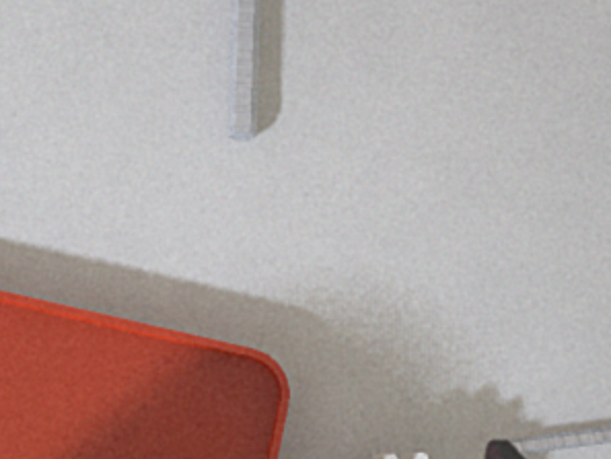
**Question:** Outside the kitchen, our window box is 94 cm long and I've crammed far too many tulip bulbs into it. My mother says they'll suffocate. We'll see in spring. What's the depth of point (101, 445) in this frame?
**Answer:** 25.1 cm

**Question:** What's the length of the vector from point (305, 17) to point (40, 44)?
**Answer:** 8 cm

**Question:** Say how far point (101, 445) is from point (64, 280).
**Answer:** 4.7 cm

